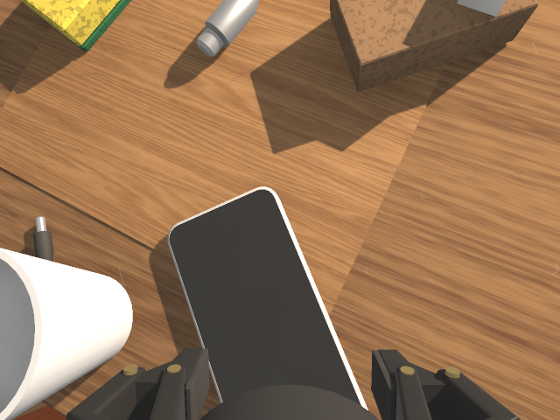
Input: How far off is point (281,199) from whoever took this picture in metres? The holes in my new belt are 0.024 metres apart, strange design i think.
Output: 0.226 metres
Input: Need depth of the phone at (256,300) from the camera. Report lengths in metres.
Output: 0.209 metres
